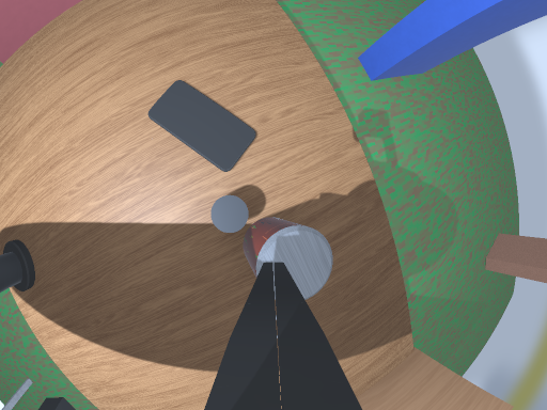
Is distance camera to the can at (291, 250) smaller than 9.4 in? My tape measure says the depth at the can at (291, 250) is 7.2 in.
yes

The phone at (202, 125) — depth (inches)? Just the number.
10.2

